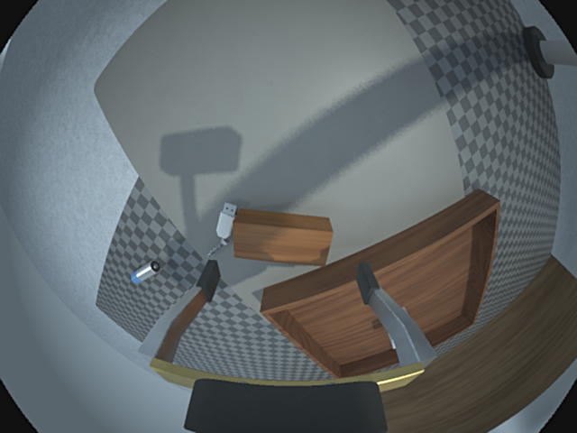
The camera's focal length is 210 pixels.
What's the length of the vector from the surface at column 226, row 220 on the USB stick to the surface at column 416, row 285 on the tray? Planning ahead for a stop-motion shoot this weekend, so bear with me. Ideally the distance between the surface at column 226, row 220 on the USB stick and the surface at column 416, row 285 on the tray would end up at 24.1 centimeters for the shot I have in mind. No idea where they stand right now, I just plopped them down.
approx. 26 centimeters
